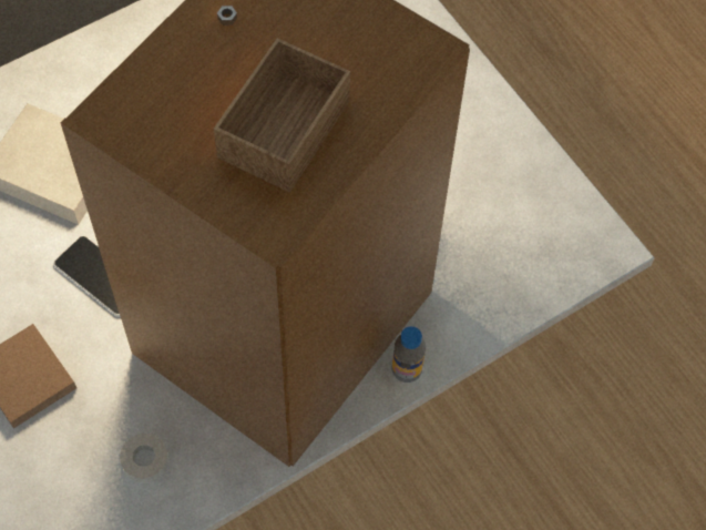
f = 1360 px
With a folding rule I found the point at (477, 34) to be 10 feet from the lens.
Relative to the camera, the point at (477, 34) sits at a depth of 10 feet.
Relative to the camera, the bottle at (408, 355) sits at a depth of 6 feet.
